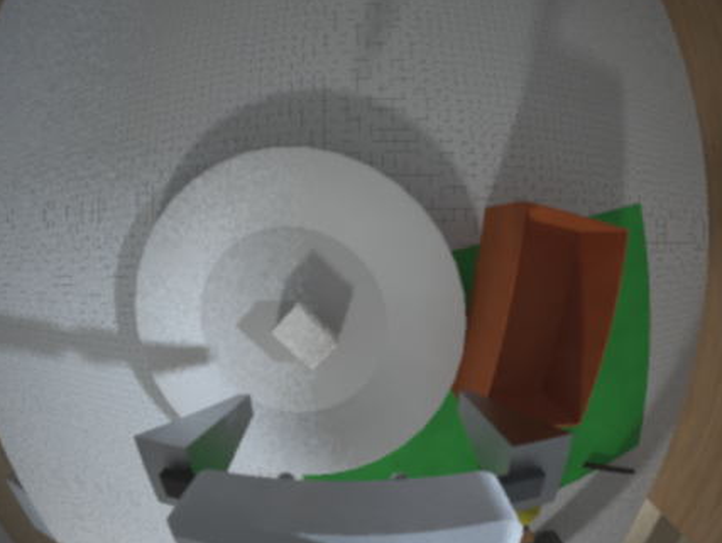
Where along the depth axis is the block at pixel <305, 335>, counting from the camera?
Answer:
The camera sees the block at pixel <305, 335> at a depth of 228 mm.
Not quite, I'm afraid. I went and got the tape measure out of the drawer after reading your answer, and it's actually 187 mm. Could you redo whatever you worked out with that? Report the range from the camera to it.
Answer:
The range from the camera to the block at pixel <305, 335> is 187 mm.
